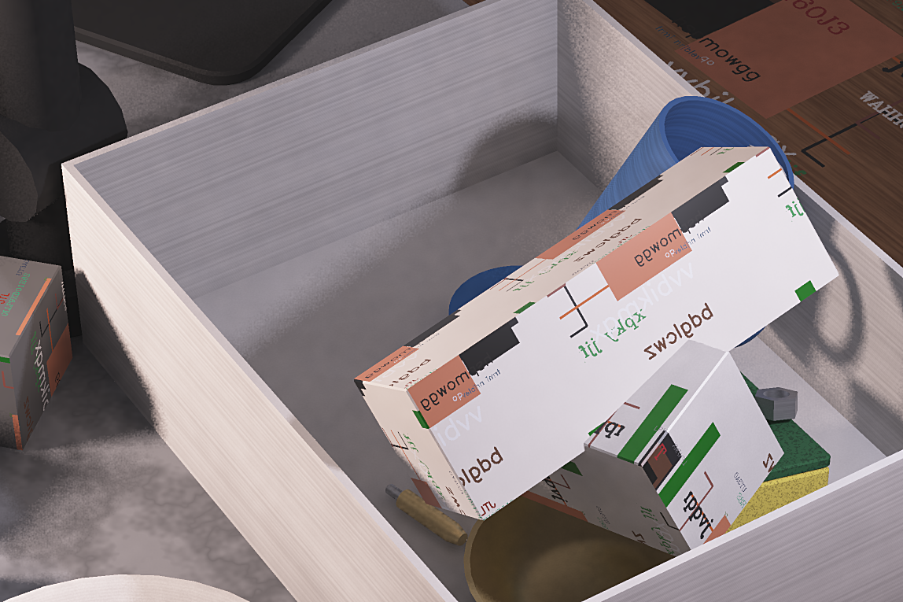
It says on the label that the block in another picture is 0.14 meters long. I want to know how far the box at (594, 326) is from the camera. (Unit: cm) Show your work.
Physical span ~ 21.5 cm
Edges: (401, 461), (796, 197)
Apparent span = sqrt((796 - 401)**2 + (461 - 197)**2) = 475 px
Focal length ~ 3290 px
Distance from the camera = focal length * physical span / apparent span = 3290 * 21.5 / 475 = 148.9 cm
